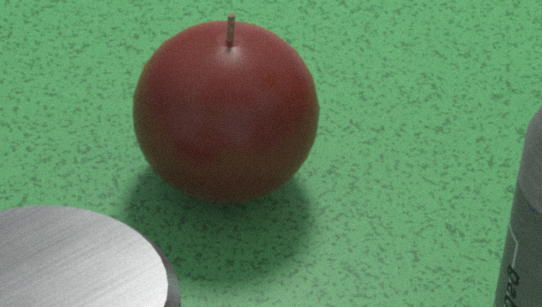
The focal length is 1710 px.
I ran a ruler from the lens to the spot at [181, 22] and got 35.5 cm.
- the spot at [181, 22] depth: 35.5 cm.
